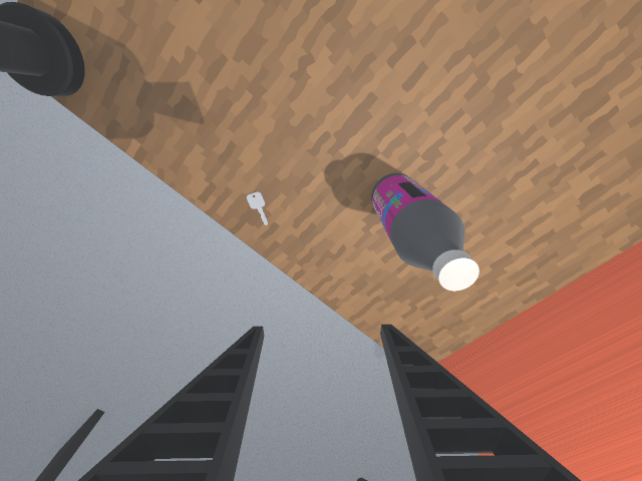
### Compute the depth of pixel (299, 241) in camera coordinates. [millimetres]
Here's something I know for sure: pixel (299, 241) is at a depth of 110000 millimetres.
It looks closer to 426 millimetres, so I'd double-check that 110000 millimetres.

